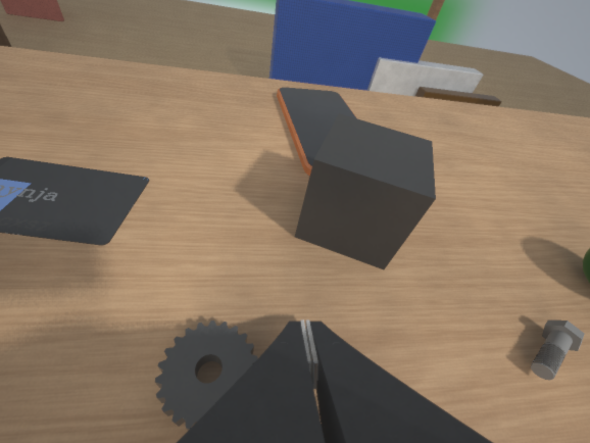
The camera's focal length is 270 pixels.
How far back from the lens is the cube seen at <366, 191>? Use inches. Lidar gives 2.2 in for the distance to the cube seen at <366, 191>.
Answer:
2.2
